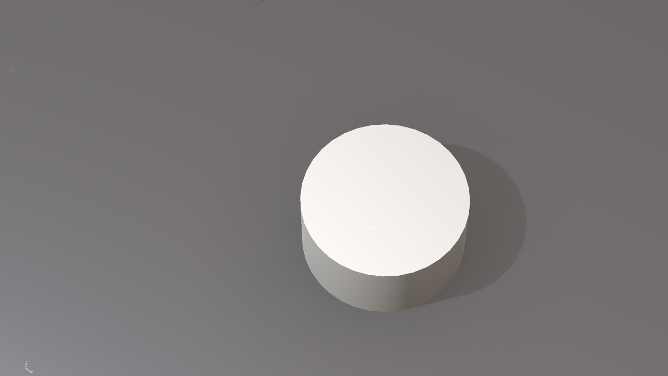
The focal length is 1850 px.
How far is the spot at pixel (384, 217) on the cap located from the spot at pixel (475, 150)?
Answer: 56 millimetres
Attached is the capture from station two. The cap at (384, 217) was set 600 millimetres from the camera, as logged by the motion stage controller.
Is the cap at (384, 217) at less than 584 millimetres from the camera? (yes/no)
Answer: no
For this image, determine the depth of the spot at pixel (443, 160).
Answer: 609 millimetres
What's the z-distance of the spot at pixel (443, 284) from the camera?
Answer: 617 millimetres
